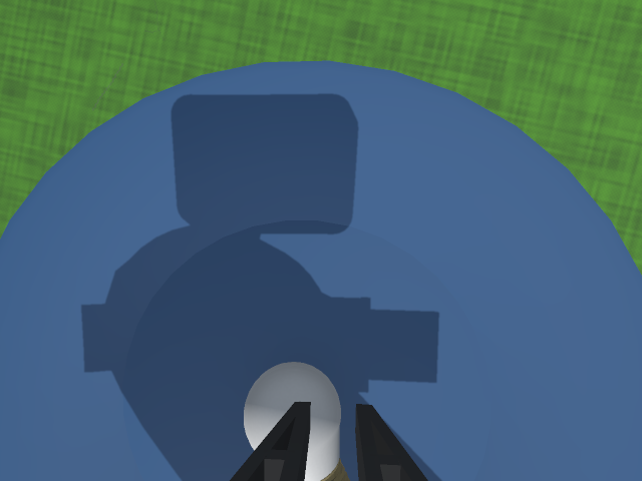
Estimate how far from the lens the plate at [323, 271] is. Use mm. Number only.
139

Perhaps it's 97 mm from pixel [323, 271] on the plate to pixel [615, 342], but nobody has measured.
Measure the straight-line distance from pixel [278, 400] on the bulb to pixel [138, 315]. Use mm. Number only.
67

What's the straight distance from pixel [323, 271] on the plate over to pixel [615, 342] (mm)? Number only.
100

